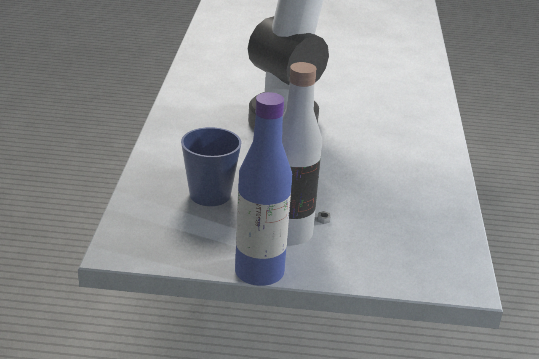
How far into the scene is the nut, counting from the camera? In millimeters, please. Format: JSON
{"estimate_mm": 1115}
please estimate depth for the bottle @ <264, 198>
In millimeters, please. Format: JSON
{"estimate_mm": 937}
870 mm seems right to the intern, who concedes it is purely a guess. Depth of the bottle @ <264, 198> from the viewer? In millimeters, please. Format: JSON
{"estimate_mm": 937}
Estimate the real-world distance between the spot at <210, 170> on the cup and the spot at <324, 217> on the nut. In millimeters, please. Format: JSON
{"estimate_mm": 161}
